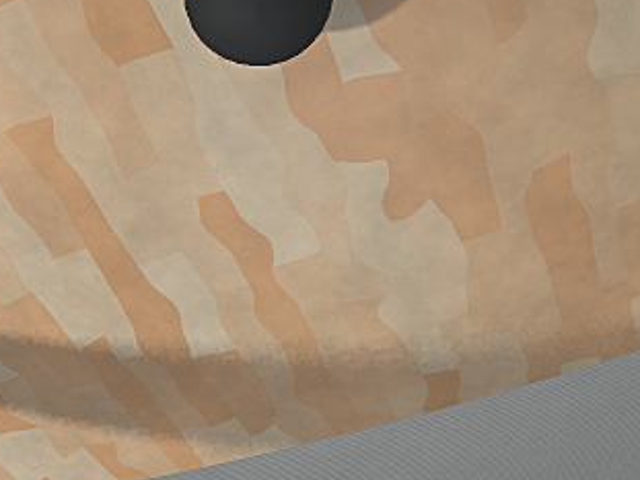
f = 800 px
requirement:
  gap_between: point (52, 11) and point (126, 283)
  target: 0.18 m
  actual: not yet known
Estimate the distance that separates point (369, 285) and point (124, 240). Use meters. 0.152 m
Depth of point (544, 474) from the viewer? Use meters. 1.662 m
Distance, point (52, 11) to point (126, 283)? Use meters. 0.181 m
